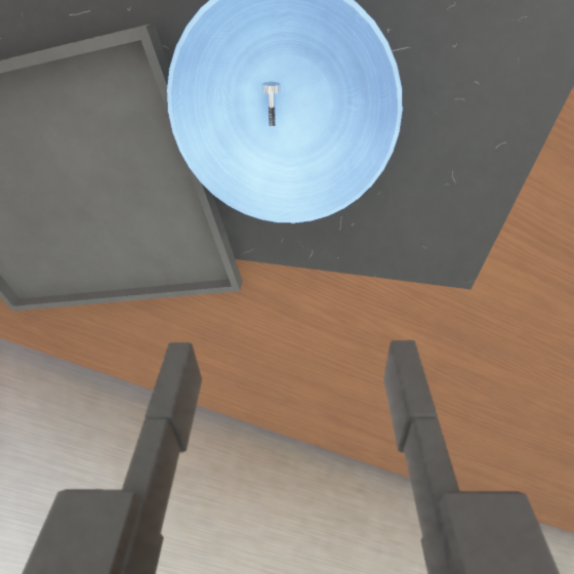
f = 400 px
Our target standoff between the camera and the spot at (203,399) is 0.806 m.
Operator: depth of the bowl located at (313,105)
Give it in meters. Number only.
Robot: 0.332
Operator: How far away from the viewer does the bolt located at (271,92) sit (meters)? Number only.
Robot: 0.316
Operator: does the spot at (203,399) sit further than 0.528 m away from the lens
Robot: Yes.
